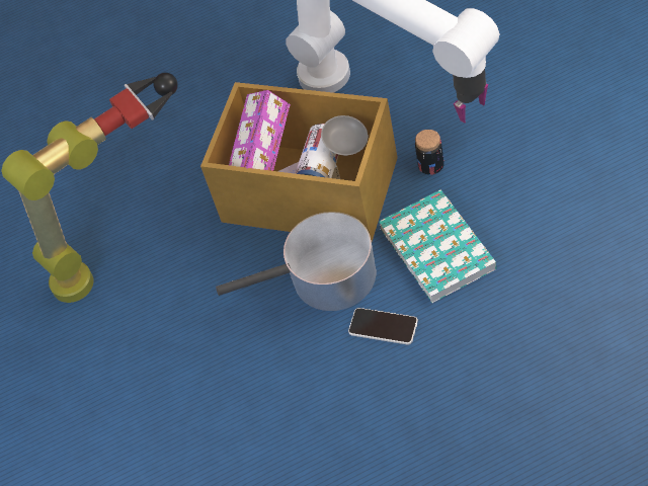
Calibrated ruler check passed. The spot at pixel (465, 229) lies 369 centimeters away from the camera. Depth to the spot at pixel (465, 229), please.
369 centimeters

